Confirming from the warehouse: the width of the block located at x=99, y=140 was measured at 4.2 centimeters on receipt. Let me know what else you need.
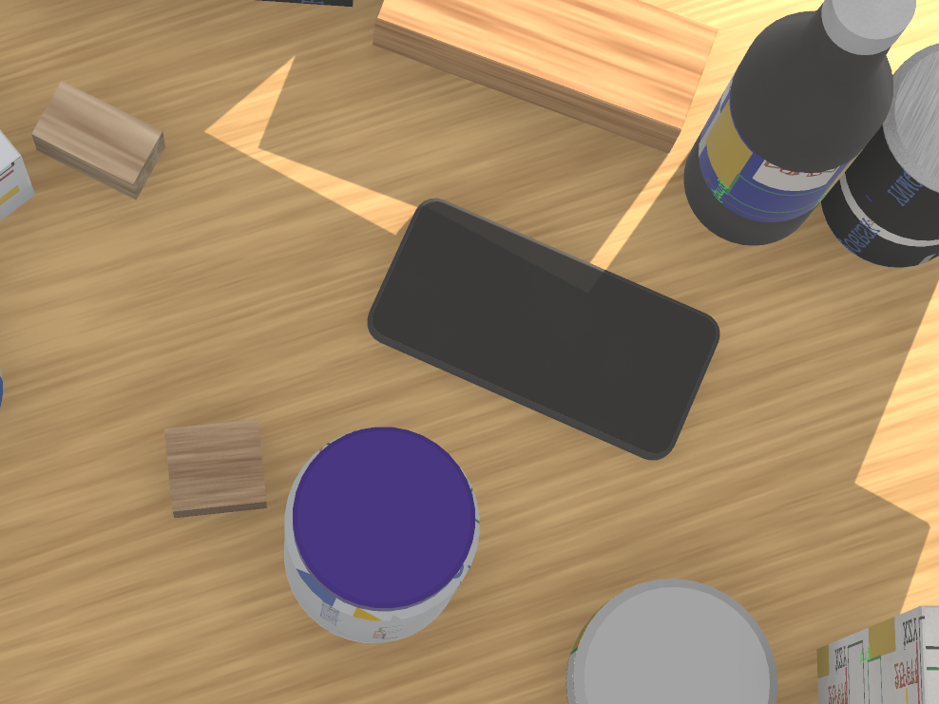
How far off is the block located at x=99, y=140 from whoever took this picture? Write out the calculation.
Real size ≈ 4.2 cm, as given
Opposite edges: (82, 172), (114, 107)
Size in the image = √((114 − 82)² + (172 − 107)²) = 72 px
Focal length ≈ 2410 px
Depth = focal length × real size / size in the image = 2410 × 4.2 / 72 = 140.6 cm
